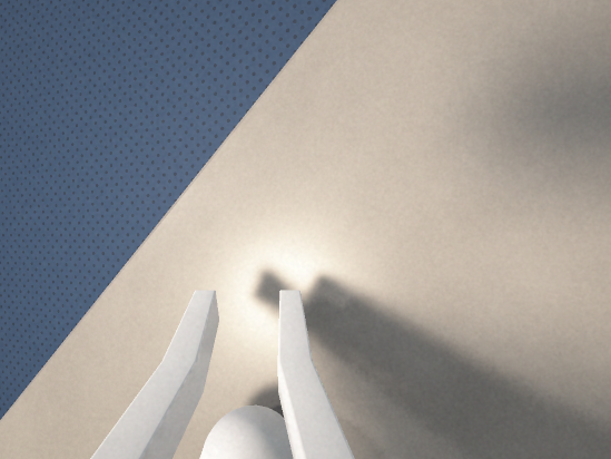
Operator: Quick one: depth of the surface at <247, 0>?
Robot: 99.2 centimeters
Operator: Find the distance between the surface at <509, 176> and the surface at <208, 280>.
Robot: 9 centimeters
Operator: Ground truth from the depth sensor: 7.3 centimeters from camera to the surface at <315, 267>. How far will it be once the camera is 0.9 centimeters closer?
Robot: 6.4 centimeters
